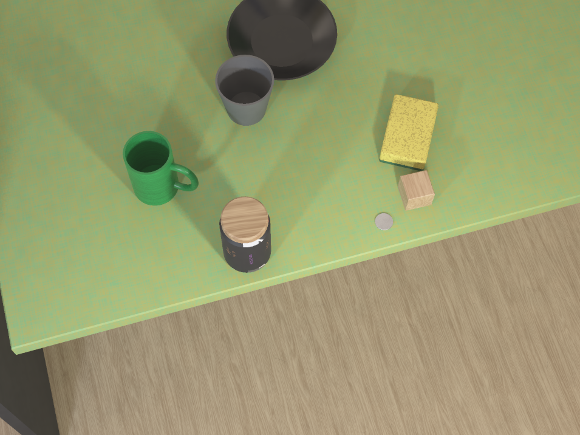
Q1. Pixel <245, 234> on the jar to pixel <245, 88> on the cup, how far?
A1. Just about 0.3 meters.

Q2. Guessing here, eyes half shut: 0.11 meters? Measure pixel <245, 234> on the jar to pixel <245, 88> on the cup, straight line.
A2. It's about 0.3 meters.

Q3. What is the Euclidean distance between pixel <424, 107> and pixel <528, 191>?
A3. 0.19 meters or so.

